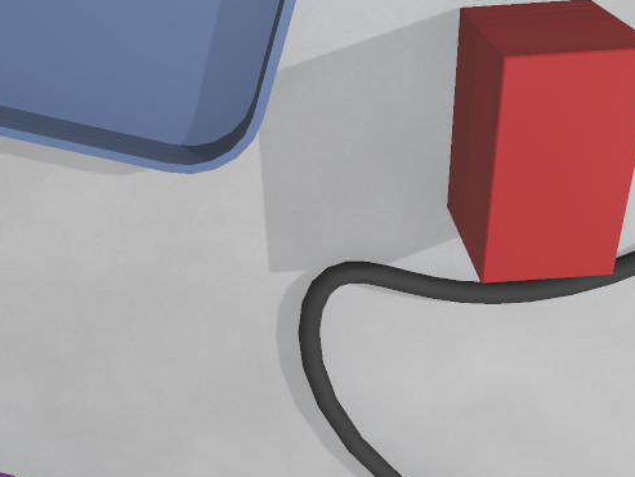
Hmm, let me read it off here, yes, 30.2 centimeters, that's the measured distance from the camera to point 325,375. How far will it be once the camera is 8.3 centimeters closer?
21.9 centimeters.
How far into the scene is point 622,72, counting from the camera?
Roughly 19.7 centimeters.
